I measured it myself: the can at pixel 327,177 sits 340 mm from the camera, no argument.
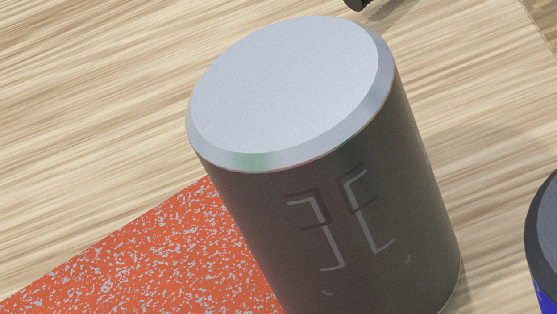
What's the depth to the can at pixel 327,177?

Depth: 340 mm.

